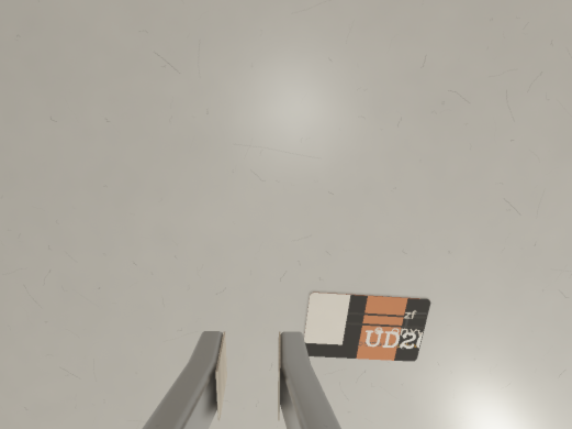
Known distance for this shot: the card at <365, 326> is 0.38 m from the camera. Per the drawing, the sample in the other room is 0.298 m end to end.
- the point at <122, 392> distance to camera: 0.397 m
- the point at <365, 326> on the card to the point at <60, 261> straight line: 0.237 m
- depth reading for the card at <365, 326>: 0.38 m
